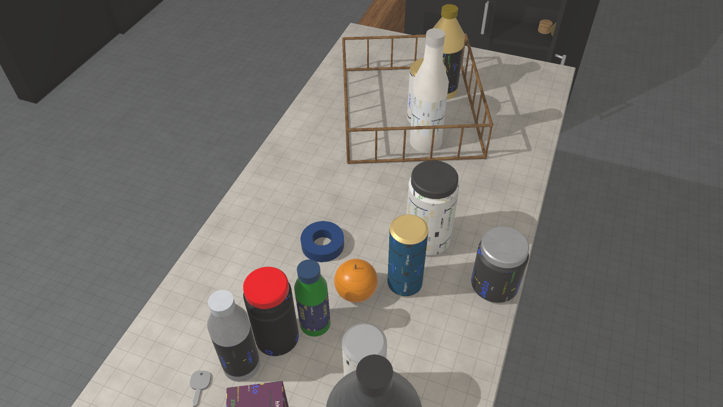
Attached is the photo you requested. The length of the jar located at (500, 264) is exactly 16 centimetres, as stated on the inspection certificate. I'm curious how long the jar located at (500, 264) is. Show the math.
Actual span = 16.0 cm, as given
No estimate is needed, so the answer is 16.0 cm.
